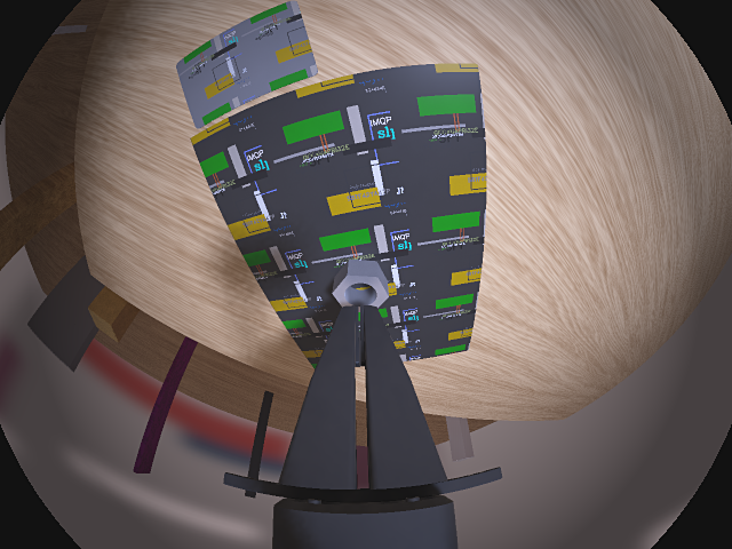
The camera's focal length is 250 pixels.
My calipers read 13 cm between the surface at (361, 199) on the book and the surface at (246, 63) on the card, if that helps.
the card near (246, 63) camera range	10.7 cm.
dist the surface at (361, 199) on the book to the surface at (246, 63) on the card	13 cm.
